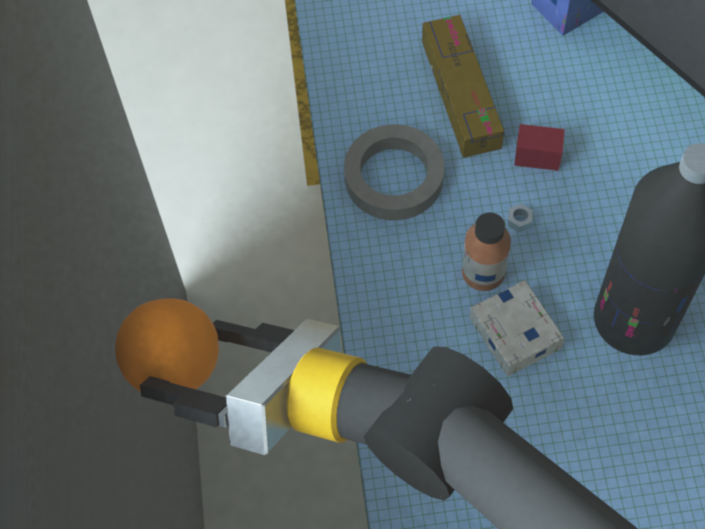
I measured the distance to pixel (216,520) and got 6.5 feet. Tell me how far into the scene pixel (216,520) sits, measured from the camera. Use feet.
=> That's given as 6.5 feet.
